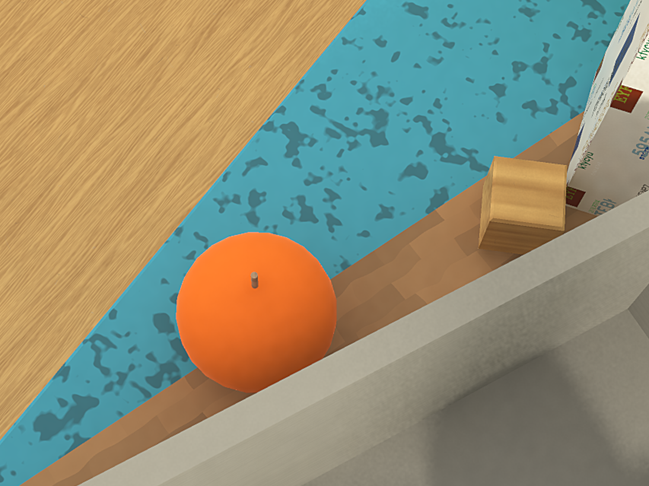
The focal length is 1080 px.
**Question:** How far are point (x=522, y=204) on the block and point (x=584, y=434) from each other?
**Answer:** The Euclidean distance from point (x=522, y=204) on the block to point (x=584, y=434) measures 3.7 inches.

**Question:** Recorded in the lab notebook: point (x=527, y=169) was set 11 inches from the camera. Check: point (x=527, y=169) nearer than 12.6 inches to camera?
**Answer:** Yes.

